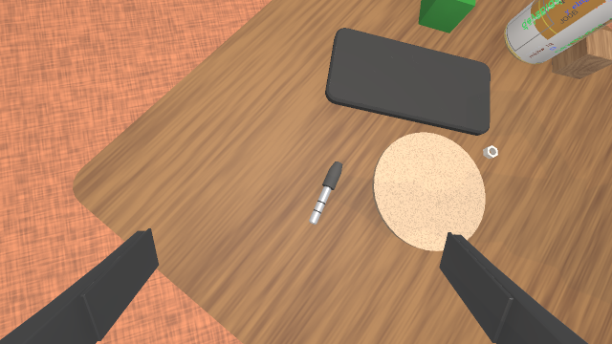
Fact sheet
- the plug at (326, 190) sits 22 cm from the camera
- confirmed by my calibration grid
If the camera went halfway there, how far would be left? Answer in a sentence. Going by the figure you gave, it's 11 cm.
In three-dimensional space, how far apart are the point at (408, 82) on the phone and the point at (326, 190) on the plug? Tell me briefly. 13.6 cm
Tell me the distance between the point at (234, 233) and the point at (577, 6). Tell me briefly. 35.2 cm
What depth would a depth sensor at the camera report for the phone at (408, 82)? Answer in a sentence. The camera is 25.2 cm from the phone at (408, 82).
